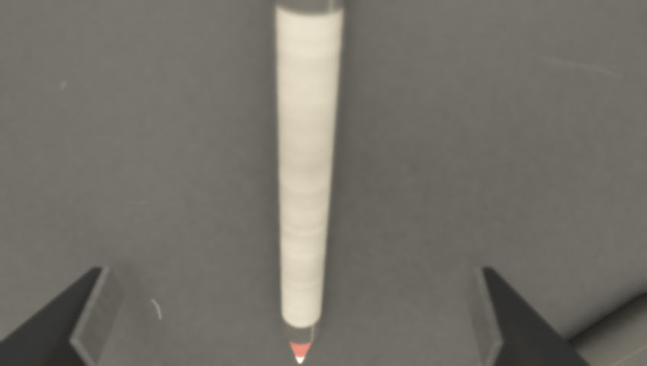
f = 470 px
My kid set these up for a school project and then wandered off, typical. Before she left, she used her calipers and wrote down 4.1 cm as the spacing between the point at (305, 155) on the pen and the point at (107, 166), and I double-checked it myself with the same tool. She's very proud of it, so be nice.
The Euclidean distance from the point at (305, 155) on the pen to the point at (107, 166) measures 4.1 cm.
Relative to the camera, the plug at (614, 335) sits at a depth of 11.3 cm.
